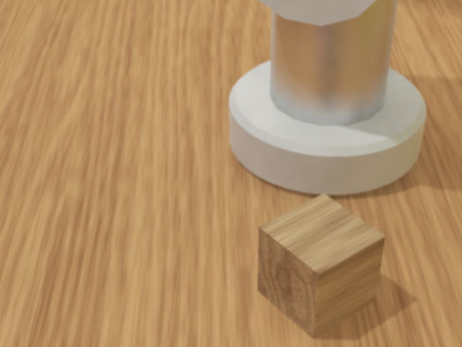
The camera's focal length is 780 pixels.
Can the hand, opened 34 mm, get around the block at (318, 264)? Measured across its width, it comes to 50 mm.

No.

